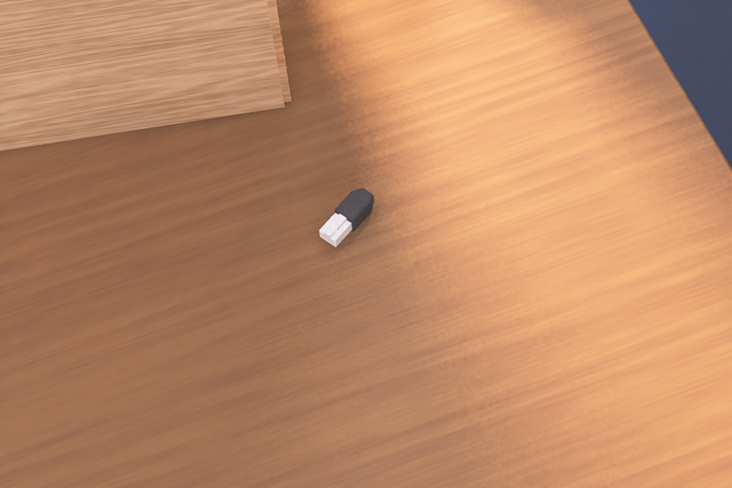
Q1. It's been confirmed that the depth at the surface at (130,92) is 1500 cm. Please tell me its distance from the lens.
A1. 1500 cm can't be right. It looks like about 95.4 cm.

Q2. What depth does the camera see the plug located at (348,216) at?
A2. about 93 cm

